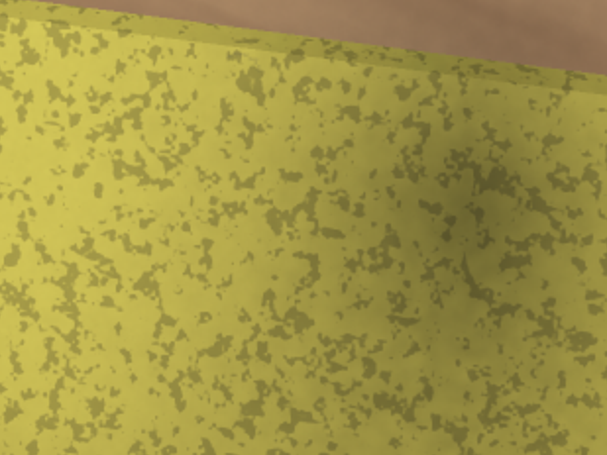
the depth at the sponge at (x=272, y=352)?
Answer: 9 centimeters
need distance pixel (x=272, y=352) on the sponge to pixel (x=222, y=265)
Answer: 0.9 centimeters
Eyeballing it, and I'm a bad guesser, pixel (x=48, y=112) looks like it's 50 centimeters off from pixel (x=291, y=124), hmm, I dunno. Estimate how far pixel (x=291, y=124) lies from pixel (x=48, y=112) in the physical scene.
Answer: 2.1 centimeters
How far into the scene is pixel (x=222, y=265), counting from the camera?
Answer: 9.1 centimeters
